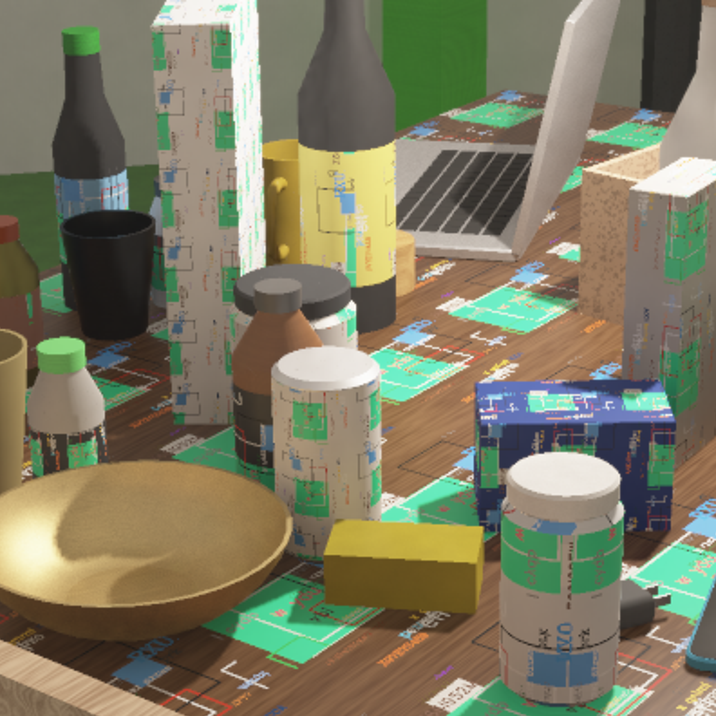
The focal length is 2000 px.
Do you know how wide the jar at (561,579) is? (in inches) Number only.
2.4

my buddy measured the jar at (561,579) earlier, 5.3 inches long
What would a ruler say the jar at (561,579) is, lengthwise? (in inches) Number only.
5.3

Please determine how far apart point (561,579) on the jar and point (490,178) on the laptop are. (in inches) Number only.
37.9

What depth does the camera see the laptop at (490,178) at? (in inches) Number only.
76.2

